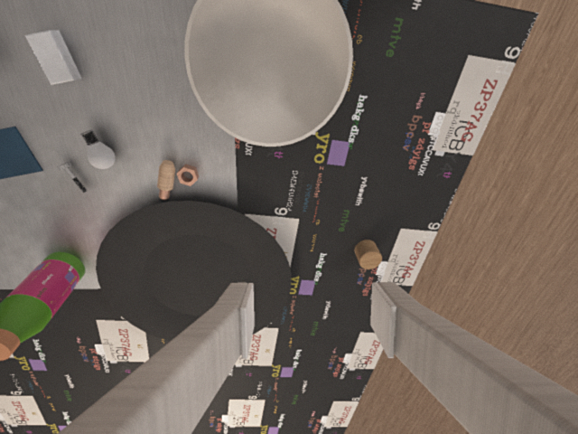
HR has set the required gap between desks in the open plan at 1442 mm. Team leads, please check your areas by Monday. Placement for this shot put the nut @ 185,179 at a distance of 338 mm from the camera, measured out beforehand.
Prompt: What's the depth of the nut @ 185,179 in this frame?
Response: 338 mm

